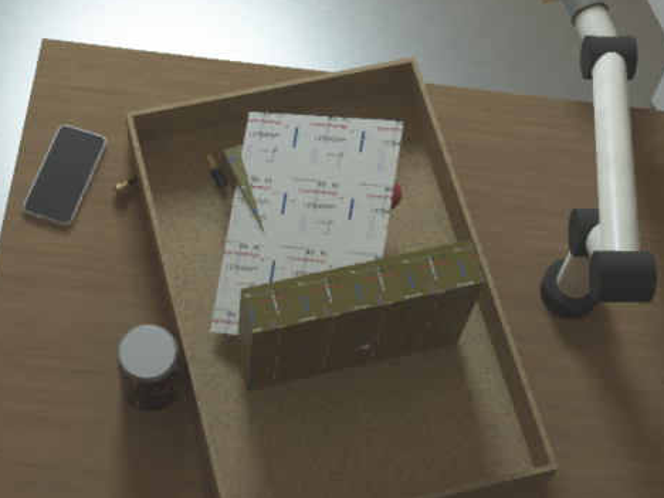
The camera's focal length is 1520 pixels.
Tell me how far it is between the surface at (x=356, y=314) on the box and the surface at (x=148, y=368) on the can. 0.26 m
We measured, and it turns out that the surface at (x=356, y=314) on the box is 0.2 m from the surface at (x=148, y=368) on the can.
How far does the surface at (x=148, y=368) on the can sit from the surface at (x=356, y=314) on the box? 0.2 m
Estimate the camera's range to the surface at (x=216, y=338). 1.5 m
